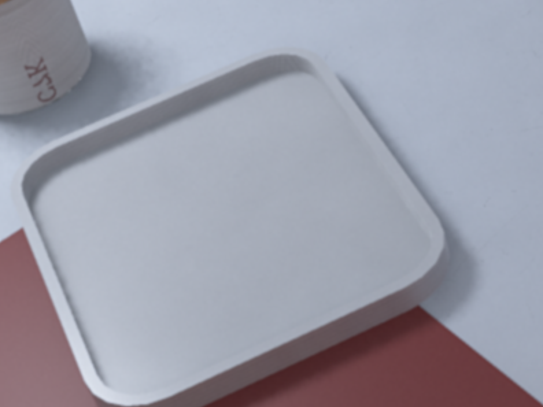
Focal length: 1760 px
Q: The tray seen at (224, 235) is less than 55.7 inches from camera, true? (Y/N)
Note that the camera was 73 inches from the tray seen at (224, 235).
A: N
